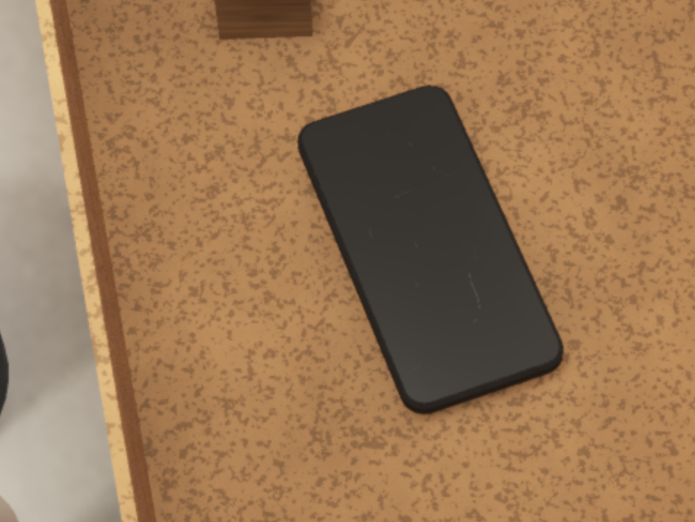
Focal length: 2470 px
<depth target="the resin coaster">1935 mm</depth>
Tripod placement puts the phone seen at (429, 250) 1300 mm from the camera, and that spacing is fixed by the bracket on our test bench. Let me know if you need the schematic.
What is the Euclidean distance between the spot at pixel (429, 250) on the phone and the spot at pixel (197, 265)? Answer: I get 124 mm.
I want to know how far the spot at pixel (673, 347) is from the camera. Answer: 1282 mm from the camera.
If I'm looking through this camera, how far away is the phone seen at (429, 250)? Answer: The camera is 1300 mm from the phone seen at (429, 250).
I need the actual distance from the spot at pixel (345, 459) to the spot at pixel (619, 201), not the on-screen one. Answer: Straight line: 209 mm.
